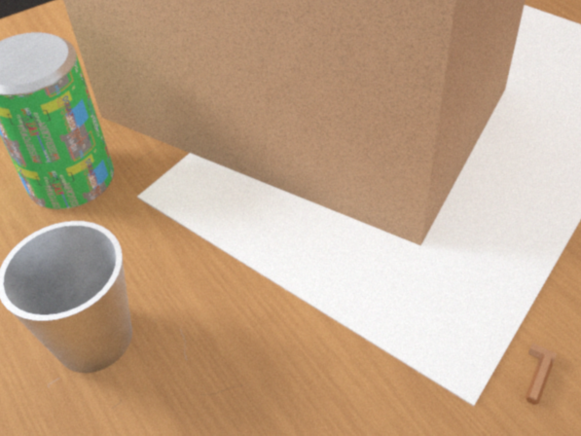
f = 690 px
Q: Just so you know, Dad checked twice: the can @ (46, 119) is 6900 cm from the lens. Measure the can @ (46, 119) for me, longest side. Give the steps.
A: 6900 cm can't be right, so I'll go by the picture.
Distance ≈ 49.5 cm
Edge pixels: (11, 37), (89, 201)
Span in pixels = √((89 - 11)² + (201 - 37)²) = 182 px
Real span = distance · span in pixels / focal length = 49.5 · 182 / 690 = 13.1 cm
